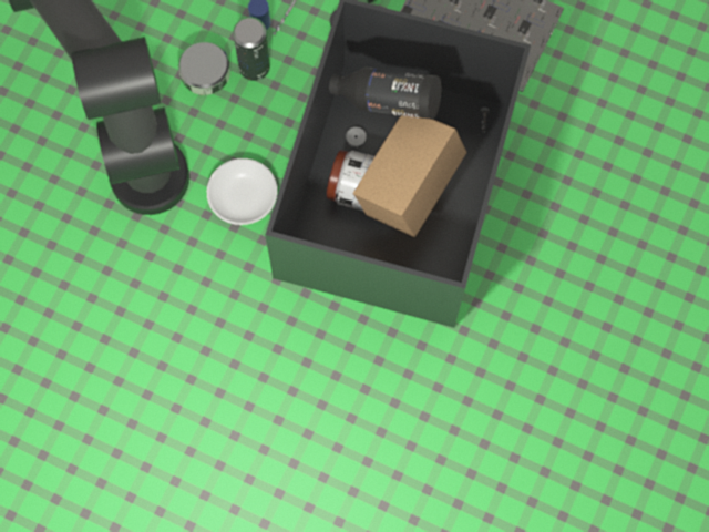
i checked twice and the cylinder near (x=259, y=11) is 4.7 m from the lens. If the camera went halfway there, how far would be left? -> 2.35 m
